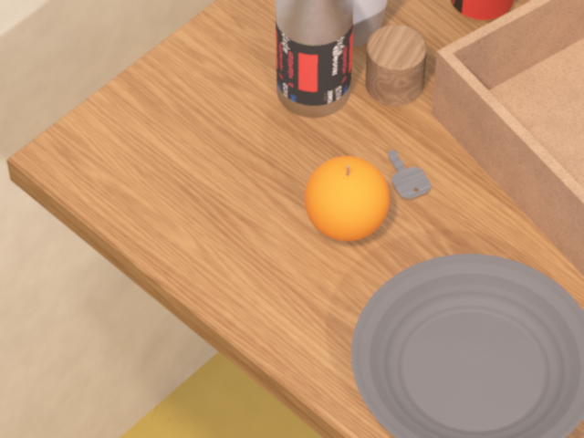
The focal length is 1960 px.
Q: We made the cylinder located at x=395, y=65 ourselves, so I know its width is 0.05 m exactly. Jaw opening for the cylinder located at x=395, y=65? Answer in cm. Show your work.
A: Real size ≈ 5.0 cm (from the question)
There's nothing to calculate: the width is 5.0 cm.
